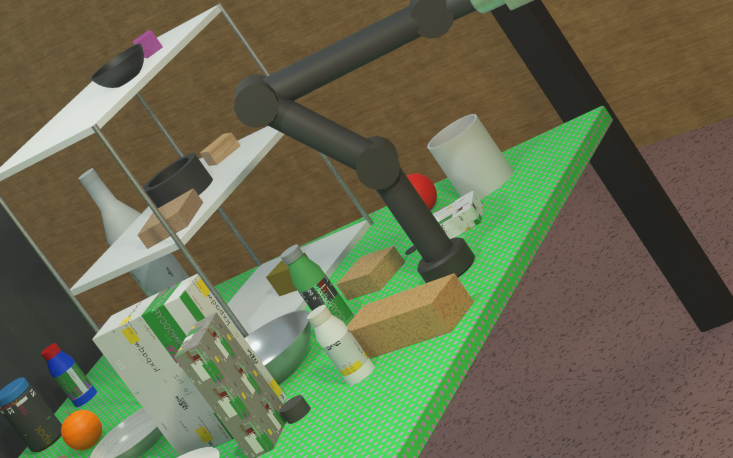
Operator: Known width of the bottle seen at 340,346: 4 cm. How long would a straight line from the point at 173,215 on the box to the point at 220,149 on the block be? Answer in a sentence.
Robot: It comes to 28 cm.
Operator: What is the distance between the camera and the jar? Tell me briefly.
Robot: 346 cm from the camera.
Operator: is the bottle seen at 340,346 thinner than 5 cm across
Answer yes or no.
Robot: Yes
